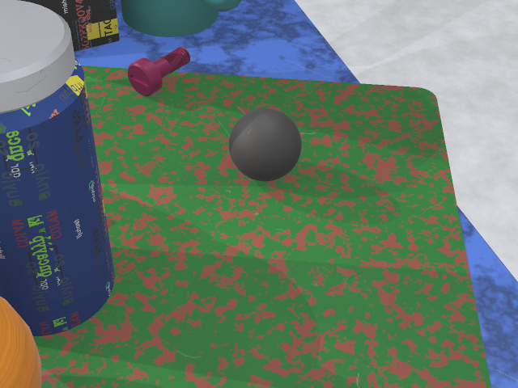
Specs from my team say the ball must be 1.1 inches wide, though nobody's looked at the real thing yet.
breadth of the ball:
1.5 inches
